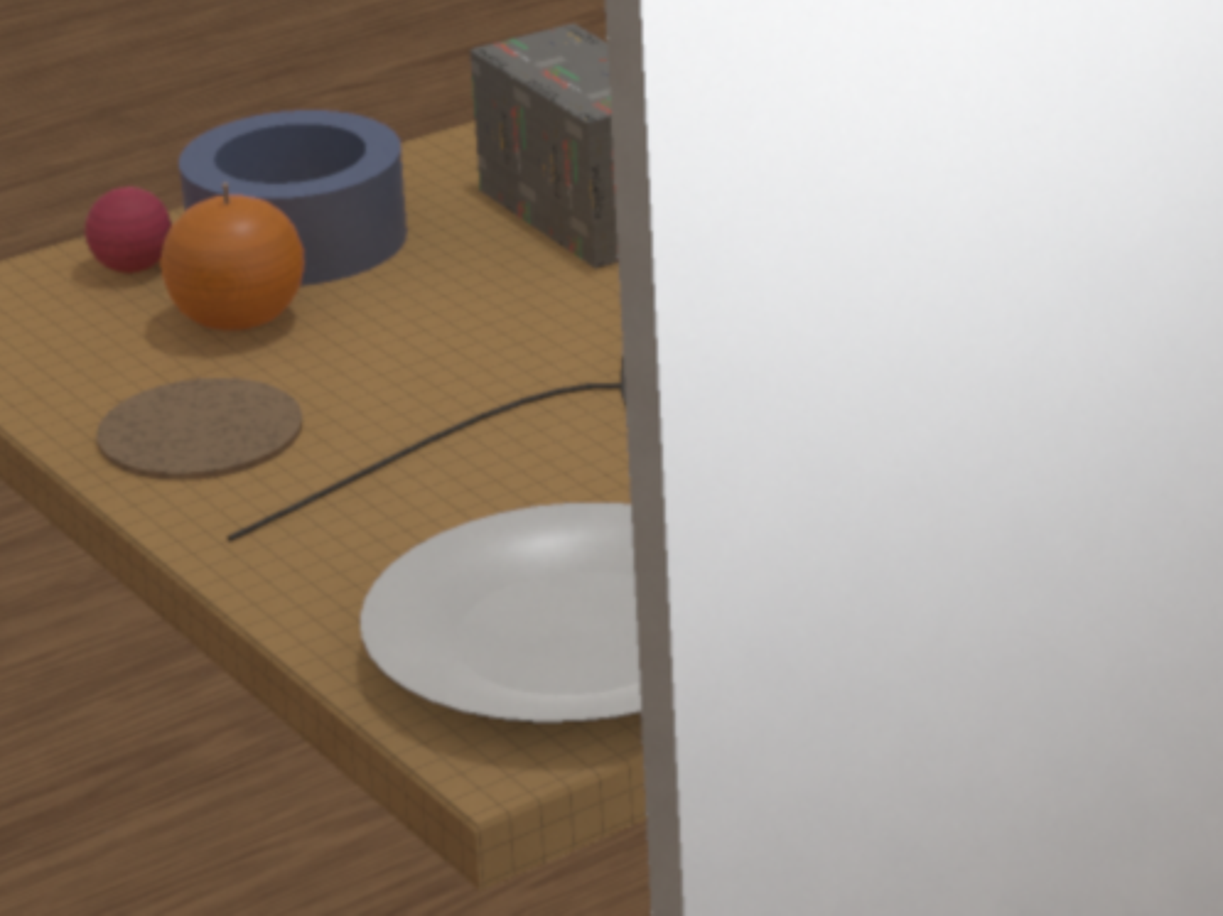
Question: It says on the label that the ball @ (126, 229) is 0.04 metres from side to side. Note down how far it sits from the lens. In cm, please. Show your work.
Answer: Actual size = 4.0 cm (from the question)
Edges: (87, 217), (162, 240)
Apparent size = √((162 − 87)² + (240 − 217)²) = 78 px
Focal length ≈ 3590 px
Distance = focal length × actual size / apparent size = 3590 × 4.0 / 78 = 184.1 cm
